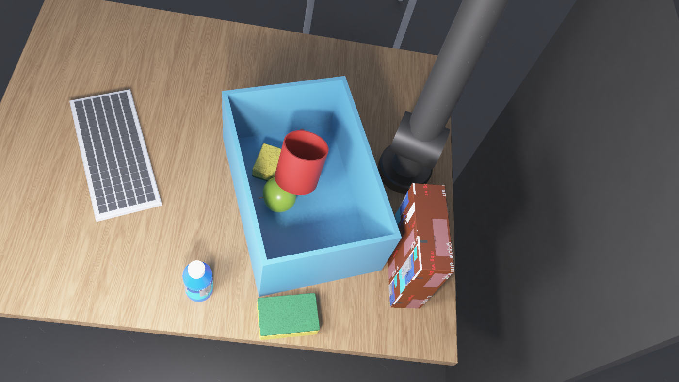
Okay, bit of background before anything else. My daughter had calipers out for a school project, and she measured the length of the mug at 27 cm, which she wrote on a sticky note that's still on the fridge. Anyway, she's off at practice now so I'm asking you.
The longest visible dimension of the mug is 27 cm.
